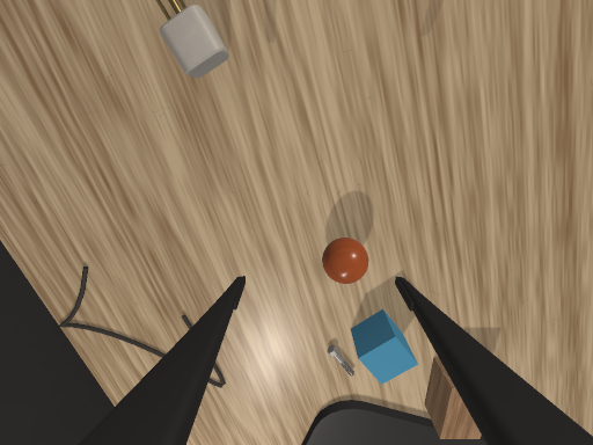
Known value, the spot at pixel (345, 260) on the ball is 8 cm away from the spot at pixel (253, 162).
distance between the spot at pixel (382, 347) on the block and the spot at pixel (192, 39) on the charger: 20 cm
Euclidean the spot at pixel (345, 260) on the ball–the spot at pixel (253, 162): 8 cm
